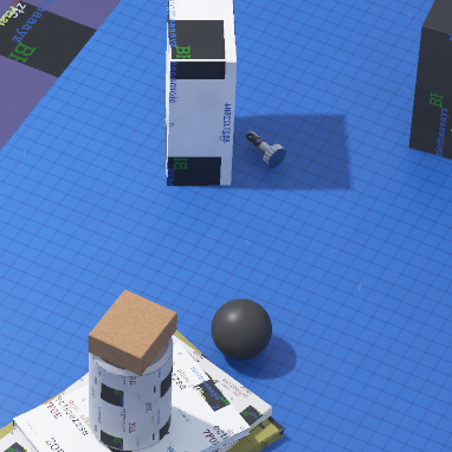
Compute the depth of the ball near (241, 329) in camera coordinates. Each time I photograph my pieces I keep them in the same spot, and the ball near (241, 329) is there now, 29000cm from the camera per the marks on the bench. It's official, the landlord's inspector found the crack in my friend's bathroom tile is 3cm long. About 294cm, going by the photo. Is 29000cm a typo?
